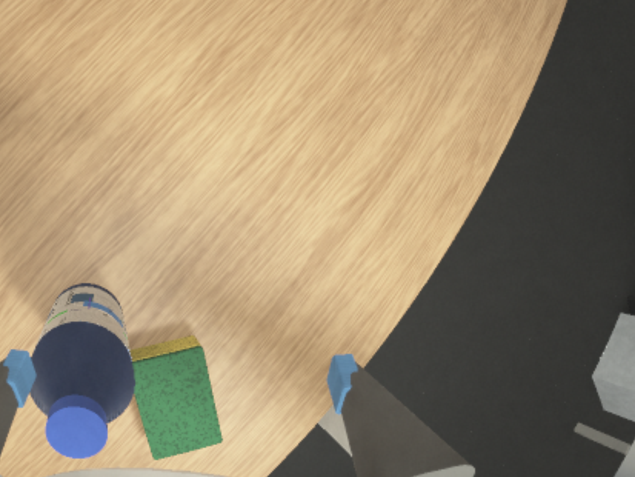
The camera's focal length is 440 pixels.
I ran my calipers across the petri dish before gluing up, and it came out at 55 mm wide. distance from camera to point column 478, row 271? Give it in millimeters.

1658 mm.

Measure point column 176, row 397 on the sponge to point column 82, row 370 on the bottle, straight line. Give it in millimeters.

172 mm.

